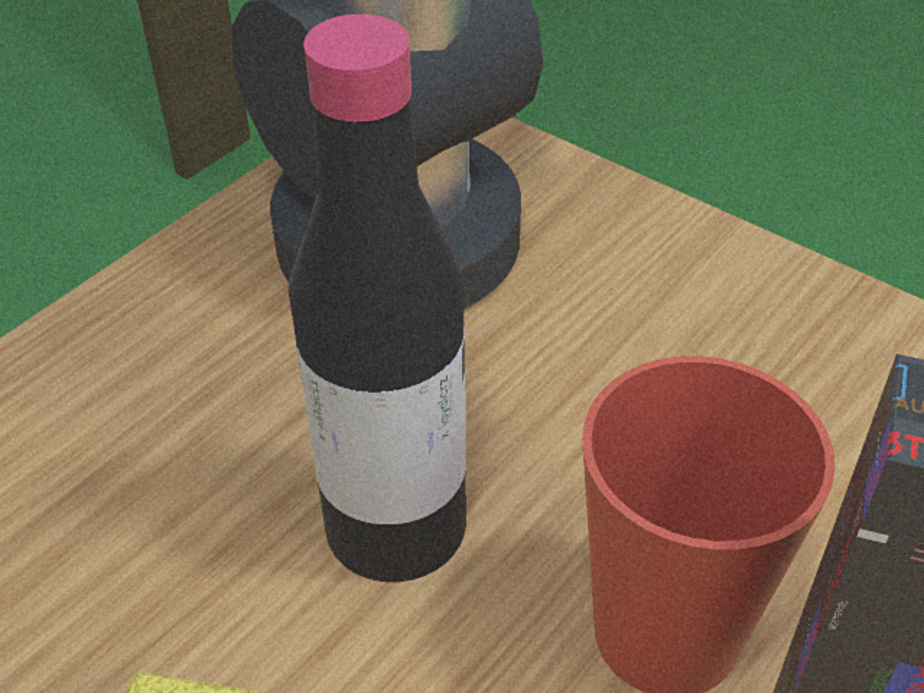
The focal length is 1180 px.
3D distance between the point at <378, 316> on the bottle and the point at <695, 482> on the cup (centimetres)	14.6
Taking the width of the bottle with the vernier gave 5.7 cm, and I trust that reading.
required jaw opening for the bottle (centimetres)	5.7
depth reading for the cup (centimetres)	44.5
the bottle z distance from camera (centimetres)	37.9
